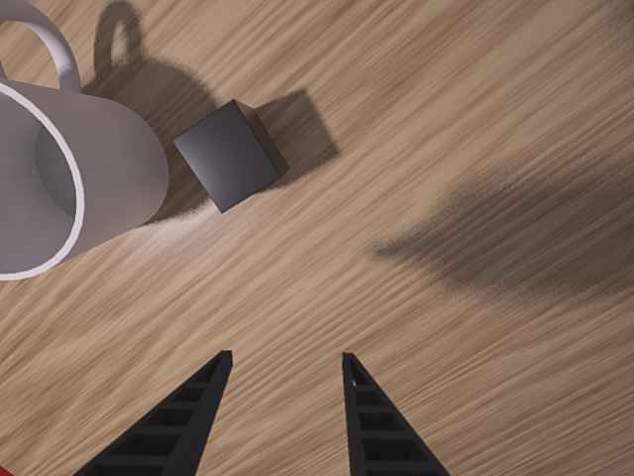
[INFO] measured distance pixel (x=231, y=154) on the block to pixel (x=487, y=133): 6.4 inches
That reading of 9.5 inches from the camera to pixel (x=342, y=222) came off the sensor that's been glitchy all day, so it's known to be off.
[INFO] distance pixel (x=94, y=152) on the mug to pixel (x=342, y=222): 5.8 inches
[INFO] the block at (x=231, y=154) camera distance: 6.5 inches
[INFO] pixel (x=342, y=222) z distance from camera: 9.1 inches
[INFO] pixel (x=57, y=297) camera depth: 9.8 inches
